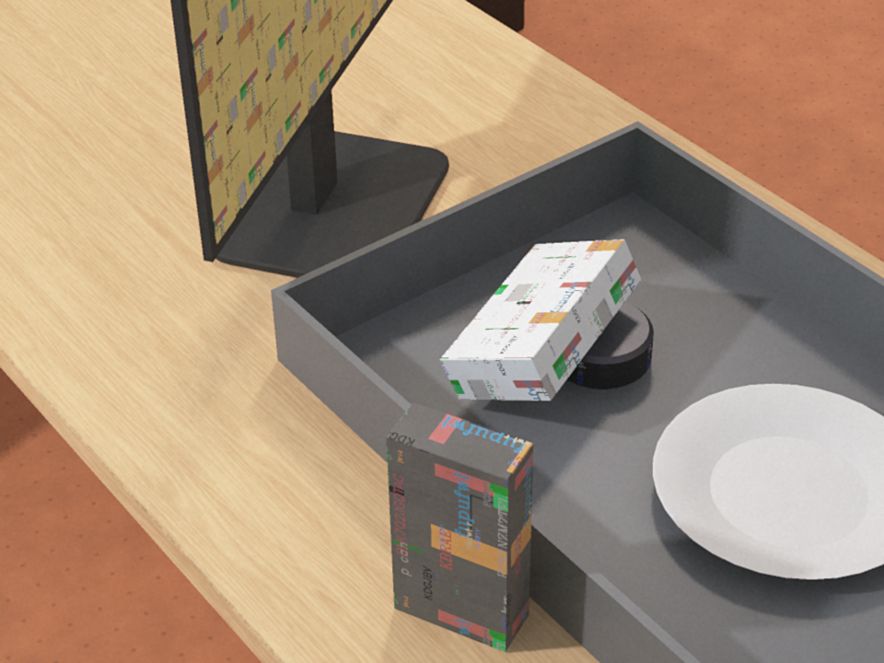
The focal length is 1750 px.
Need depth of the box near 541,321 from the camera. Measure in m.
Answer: 1.36
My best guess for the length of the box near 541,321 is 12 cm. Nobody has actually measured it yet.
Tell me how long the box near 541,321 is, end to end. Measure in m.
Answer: 0.17
